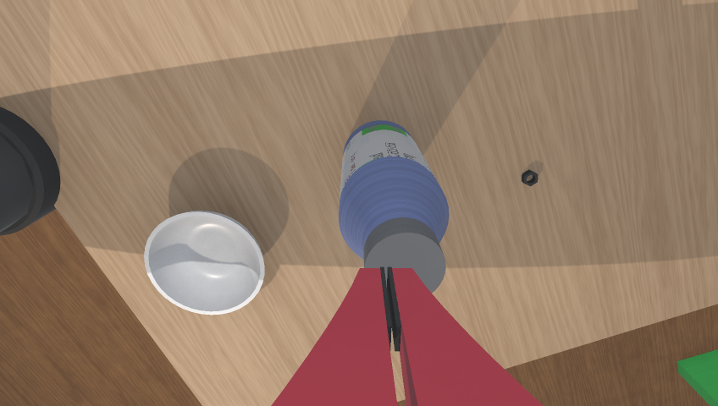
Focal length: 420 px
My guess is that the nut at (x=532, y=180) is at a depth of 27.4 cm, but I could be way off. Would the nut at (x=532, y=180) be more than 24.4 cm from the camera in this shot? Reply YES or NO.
YES
